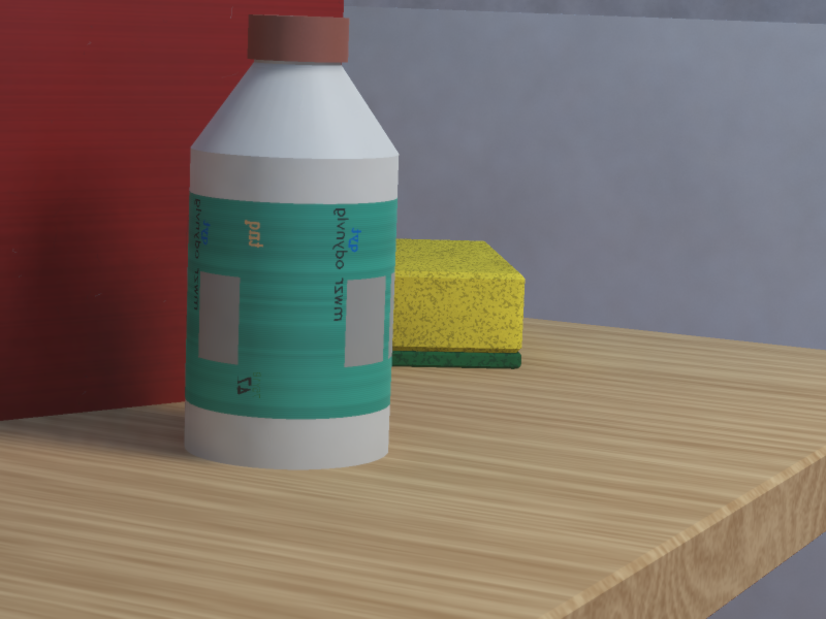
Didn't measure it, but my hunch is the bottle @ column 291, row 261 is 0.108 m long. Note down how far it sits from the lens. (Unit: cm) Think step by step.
Physical size ≈ 13.2 cm
Opposite edges: (286, 469), (298, 15)
Size in pixels = sqrt((298 - 286)^2 + (469 - 15)^2) = 454 px
Focal length ≈ 2100 px
Depth = focal length * physical size / size in pixels = 2100 * 13.2 / 454 = 61.1 cm
